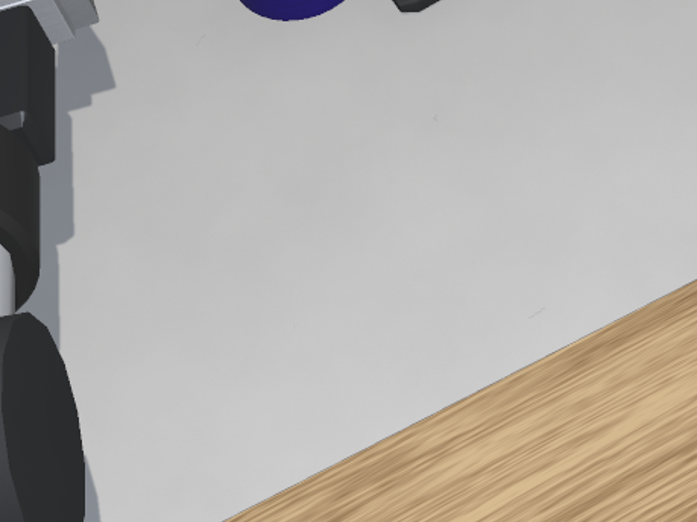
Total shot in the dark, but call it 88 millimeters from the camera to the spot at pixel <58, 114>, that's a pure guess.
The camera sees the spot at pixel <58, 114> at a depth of 859 millimeters.
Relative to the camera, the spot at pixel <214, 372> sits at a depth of 782 millimeters.
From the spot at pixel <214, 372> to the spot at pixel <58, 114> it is 141 millimeters.
